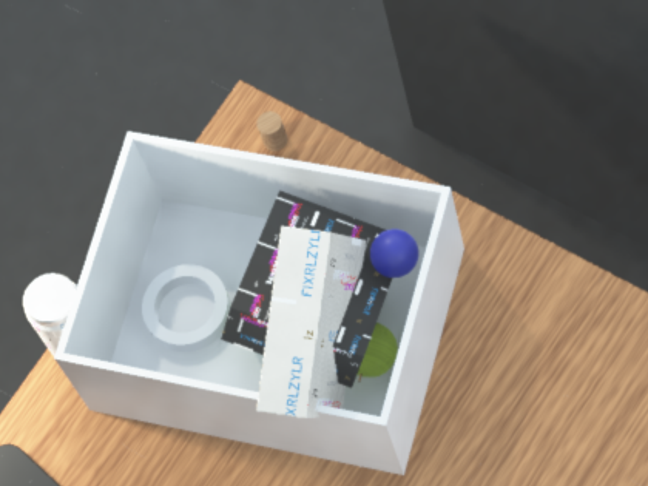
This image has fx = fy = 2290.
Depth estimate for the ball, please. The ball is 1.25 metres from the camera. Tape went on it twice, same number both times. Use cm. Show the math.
Depth ≈ 125.0 cm, as given
There's nothing to calculate: the depth is 125.0 cm.
